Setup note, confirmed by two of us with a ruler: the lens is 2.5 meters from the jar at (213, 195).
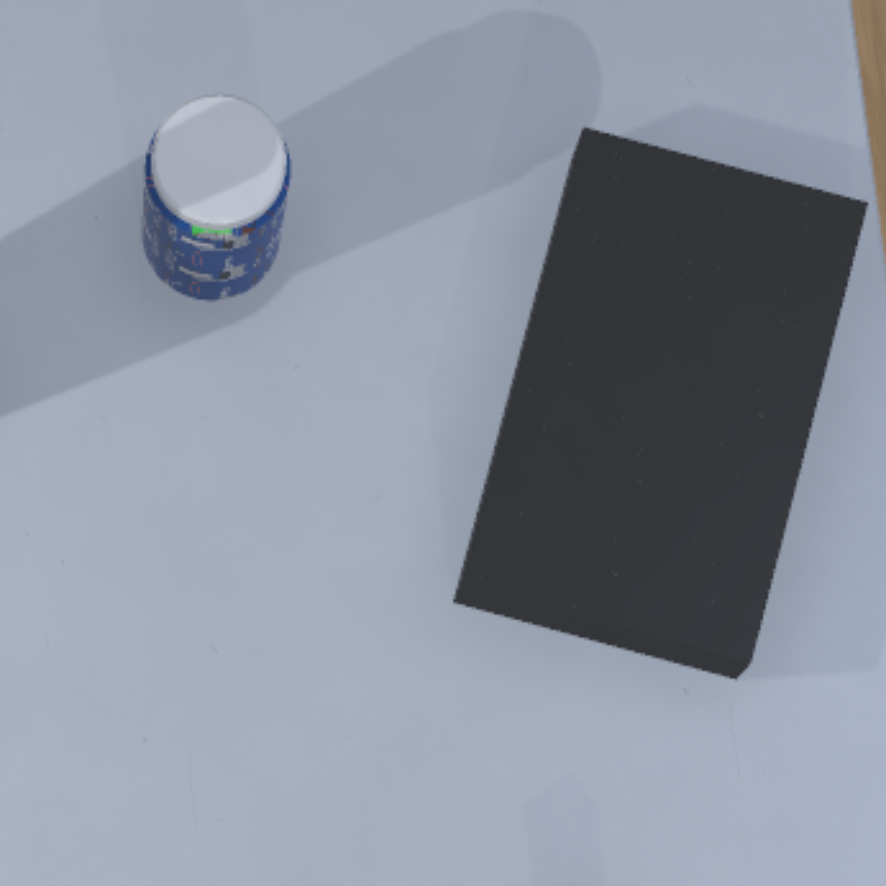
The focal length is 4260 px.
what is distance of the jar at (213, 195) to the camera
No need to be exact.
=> 2.5 meters
